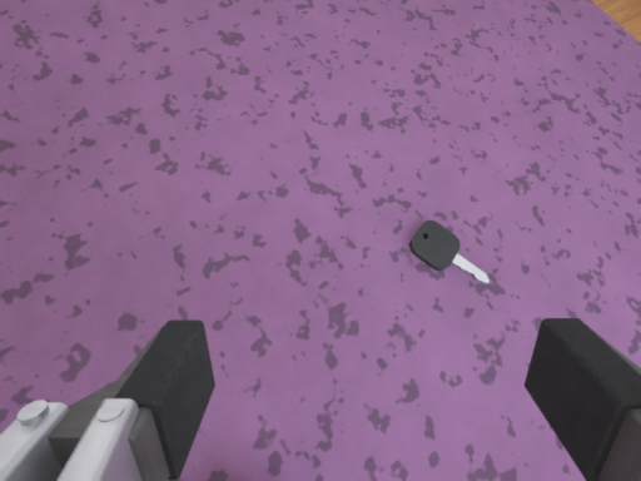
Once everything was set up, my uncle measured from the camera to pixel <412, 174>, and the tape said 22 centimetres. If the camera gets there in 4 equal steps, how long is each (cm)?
5.5 centimetres
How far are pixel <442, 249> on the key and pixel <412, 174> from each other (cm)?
5.2 centimetres
